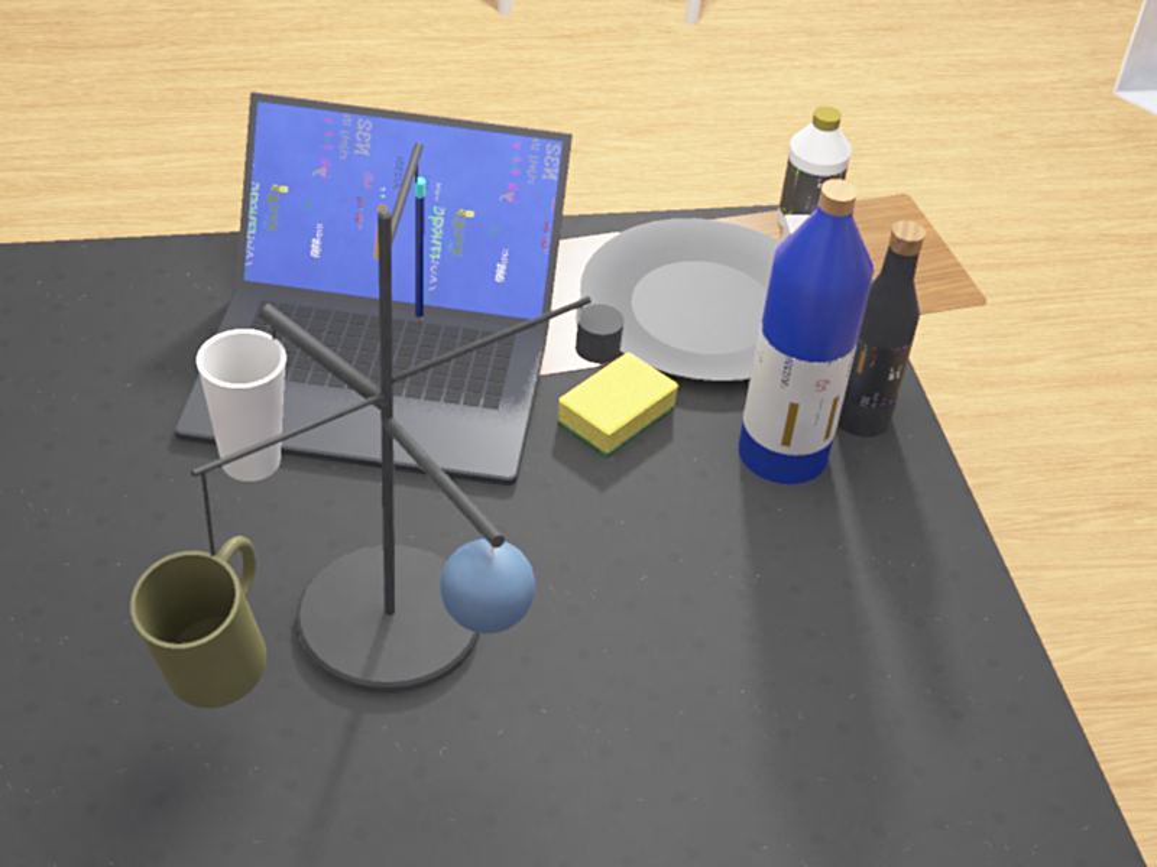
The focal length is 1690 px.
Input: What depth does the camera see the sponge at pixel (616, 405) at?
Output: About 1.62 m
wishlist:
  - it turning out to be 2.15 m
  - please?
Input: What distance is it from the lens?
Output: About 1.62 m
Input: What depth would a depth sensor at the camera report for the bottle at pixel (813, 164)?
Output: About 1.82 m
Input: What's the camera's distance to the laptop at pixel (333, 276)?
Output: About 1.73 m
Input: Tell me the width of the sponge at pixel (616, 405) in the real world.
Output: About 0.07 m
